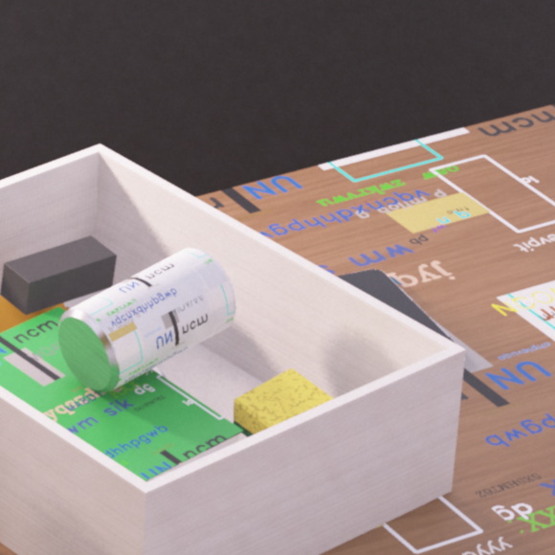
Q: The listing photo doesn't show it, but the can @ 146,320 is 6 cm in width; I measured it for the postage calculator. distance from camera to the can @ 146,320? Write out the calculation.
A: True span = 6.0 cm (as stated)
Endpoints: (126, 280), (168, 359)
Span in pixels = √((168 − 126)² + (359 − 280)²) = 89 px
Focal length ≈ 3240 px
Distance = focal length × true span ÷ span in pixels = 3240 × 6.0 ÷ 89 = 218.4 cm
